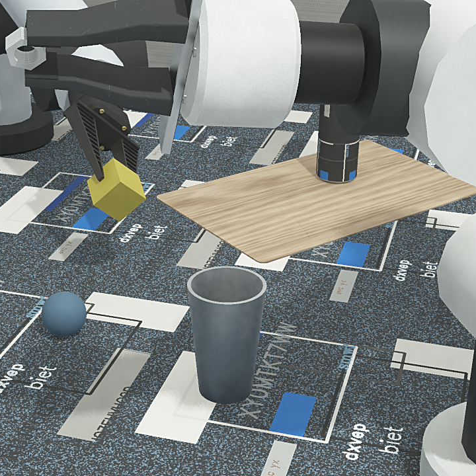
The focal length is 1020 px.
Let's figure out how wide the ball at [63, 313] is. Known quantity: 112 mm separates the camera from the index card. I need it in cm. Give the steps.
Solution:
Distance from the camera ≈ 95.7 cm
Edge pixels: (41, 314), (86, 314)
Apparent span = 86 - 41 = 45 px
Actual span = distance from the camera × apparent span / focal length = 95.7 × 45 / 1020 = 4.2 cm
